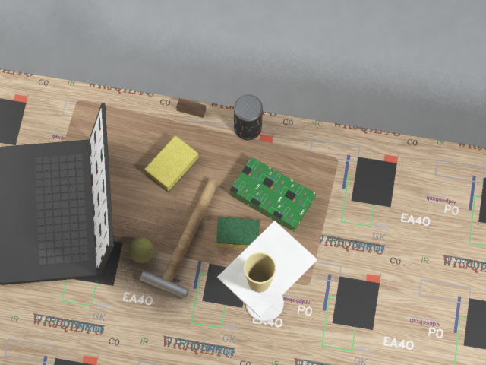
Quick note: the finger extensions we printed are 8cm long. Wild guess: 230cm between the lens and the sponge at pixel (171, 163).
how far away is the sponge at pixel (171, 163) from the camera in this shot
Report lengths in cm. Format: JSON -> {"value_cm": 321}
